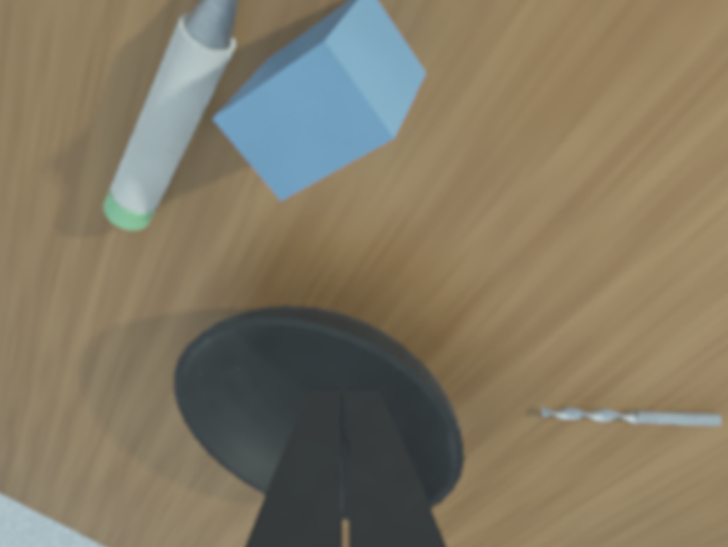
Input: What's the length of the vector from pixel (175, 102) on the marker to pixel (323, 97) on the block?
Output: About 2.2 inches, straight-line.
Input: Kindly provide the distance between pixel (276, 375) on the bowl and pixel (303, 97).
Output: My estimate is 5.4 inches.
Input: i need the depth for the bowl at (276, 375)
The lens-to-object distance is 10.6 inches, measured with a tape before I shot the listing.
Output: 10.6 inches from the camera.
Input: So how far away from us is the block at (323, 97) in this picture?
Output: 6.1 inches from the camera.
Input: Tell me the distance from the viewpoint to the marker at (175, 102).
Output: That's 7.5 inches.
